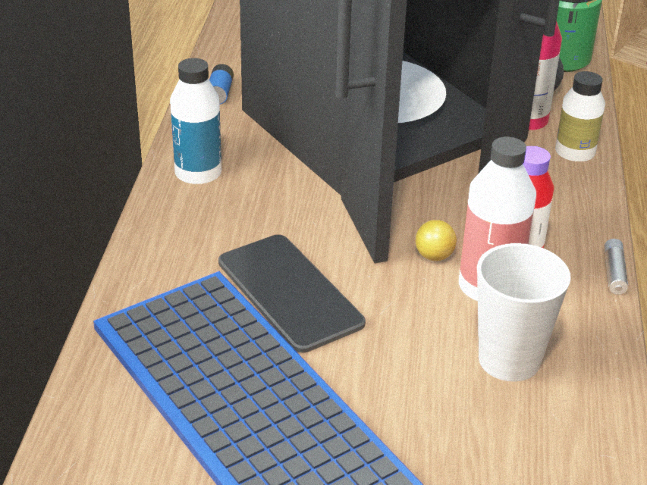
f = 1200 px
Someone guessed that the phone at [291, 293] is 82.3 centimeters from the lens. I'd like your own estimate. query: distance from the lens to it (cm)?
approx. 111.7 centimeters
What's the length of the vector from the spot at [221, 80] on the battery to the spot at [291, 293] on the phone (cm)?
approx. 36.8 centimeters
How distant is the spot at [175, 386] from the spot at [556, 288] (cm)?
approx. 33.2 centimeters
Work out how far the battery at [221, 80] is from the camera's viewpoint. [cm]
approx. 138.7 centimeters
